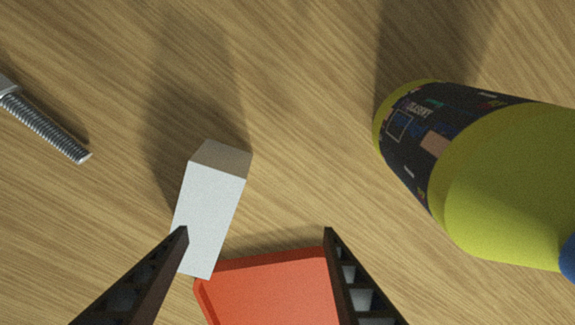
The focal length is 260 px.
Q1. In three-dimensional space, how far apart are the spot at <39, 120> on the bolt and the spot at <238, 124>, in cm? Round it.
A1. 12 centimeters.

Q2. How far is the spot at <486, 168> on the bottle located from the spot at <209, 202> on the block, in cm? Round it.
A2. 14 centimeters.

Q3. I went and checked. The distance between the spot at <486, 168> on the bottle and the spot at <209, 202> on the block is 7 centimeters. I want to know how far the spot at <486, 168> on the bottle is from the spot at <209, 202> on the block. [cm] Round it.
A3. 7 centimeters.

